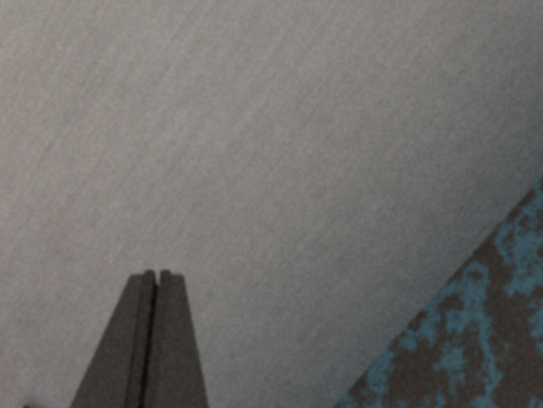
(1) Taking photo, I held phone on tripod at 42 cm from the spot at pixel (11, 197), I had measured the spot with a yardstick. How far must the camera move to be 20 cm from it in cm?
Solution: That would be 22 cm.
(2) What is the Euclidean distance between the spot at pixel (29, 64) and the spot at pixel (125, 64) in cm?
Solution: 4.7 cm
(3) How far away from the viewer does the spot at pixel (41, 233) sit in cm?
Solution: It's 43.7 cm away.
